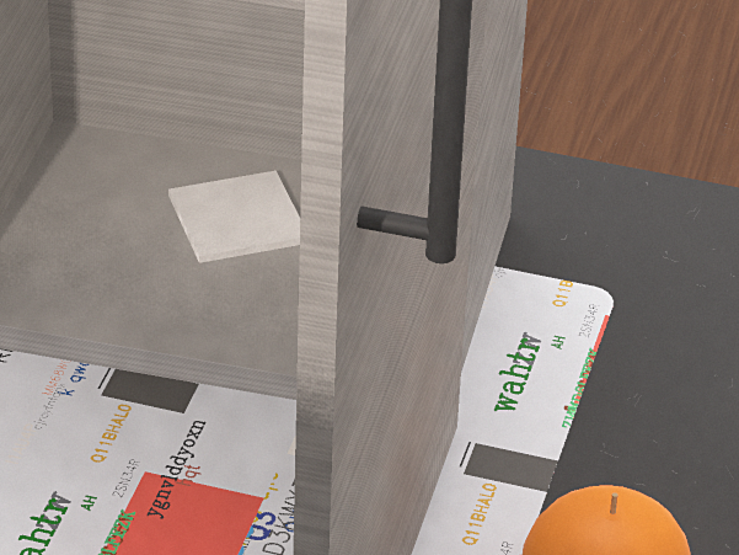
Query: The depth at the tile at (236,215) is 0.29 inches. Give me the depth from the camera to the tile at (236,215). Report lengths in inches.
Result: About 58 inches, going by the photo. Is 0.29 inches a typo?
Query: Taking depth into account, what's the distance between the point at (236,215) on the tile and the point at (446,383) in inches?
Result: 7.8 inches
